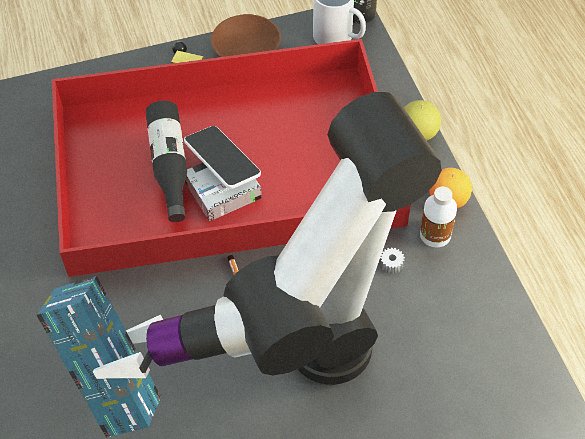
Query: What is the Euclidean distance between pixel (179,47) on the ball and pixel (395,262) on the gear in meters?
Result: 0.65 m
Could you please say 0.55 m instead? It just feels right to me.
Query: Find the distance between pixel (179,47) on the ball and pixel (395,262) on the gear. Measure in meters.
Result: 0.65 m
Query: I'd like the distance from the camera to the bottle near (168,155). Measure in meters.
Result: 1.74 m
